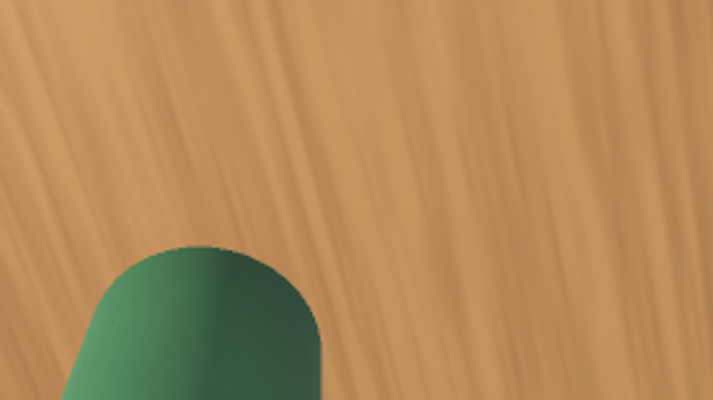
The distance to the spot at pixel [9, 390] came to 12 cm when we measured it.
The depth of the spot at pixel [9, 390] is 12 cm.
